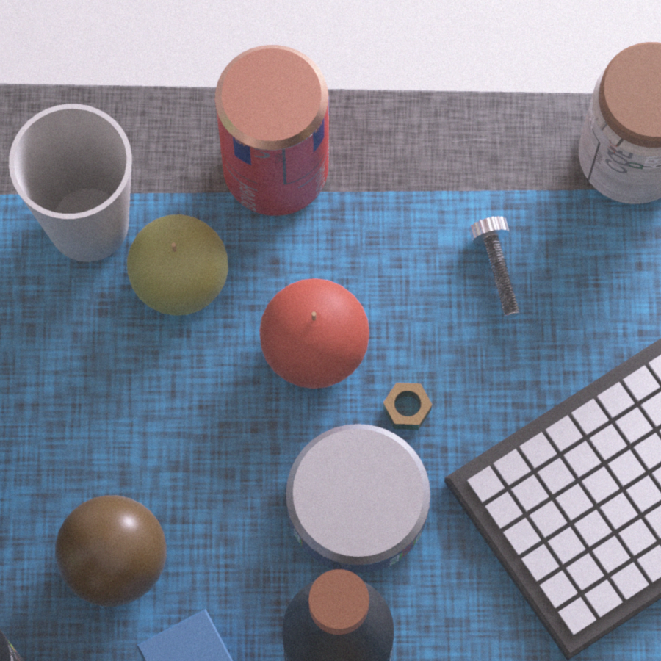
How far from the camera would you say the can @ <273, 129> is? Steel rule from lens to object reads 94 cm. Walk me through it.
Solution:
Depth: about 94.0 cm (given)
Answer: 94.0 cm
